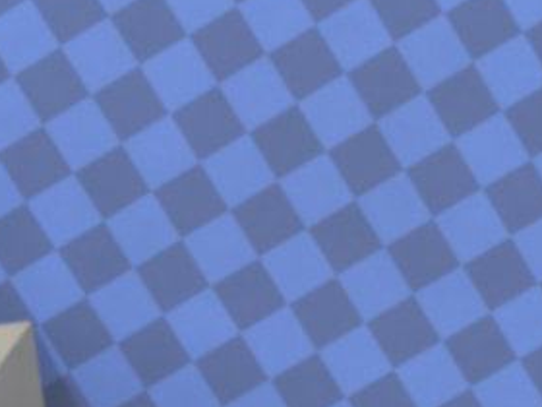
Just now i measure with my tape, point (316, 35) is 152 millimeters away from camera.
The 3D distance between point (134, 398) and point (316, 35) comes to 60 millimeters.
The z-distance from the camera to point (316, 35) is 152 millimeters.
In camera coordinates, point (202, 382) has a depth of 161 millimeters.
